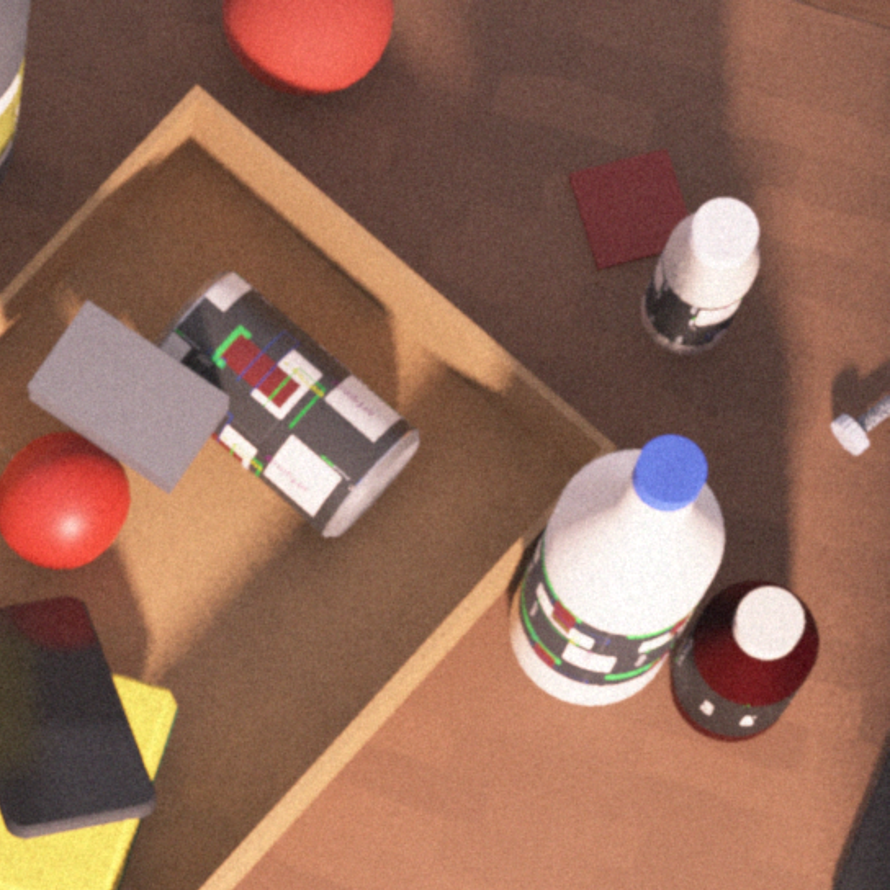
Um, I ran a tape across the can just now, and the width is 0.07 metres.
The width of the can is 0.07 metres.
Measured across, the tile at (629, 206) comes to 0.05 metres.
